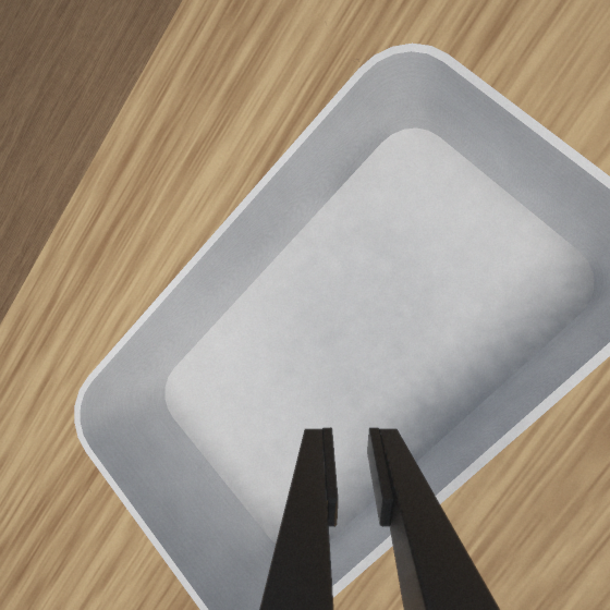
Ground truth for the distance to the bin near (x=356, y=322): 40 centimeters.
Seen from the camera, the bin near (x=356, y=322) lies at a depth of 40 centimeters.
